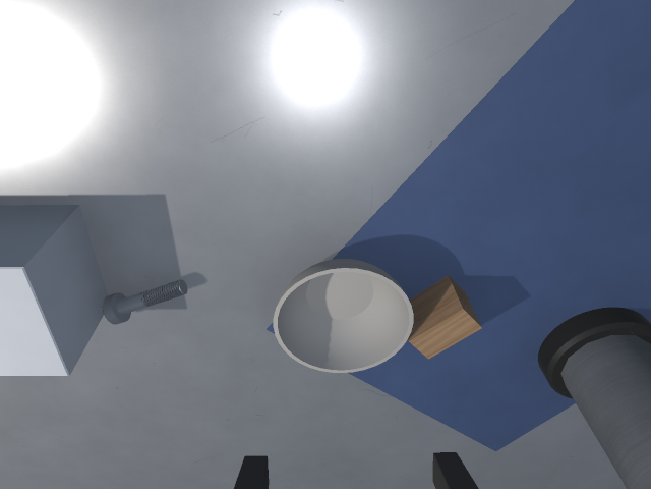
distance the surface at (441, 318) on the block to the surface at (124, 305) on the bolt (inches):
9
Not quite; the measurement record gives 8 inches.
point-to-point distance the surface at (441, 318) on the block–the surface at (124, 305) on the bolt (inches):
8
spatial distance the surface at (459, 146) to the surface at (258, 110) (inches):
4
